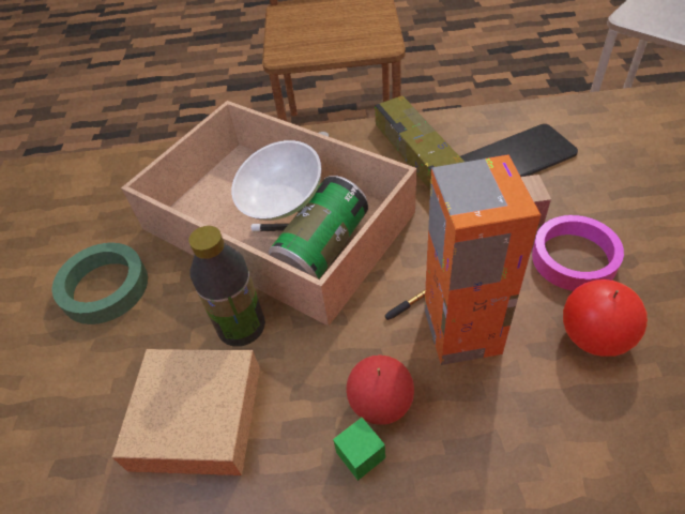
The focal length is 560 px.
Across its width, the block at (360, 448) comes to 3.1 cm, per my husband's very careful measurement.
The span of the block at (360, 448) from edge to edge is 3.1 cm.
